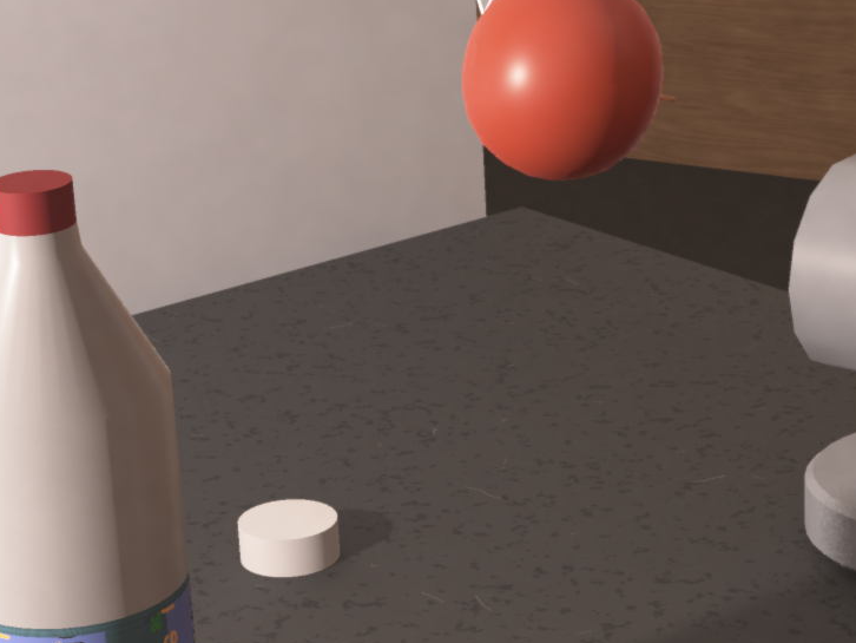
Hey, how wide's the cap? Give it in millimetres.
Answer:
50 millimetres
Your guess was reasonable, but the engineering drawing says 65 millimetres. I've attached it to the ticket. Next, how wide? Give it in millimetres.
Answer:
65 millimetres
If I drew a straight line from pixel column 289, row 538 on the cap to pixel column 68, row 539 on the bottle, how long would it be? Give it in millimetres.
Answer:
530 millimetres
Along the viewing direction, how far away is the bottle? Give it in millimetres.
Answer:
1217 millimetres
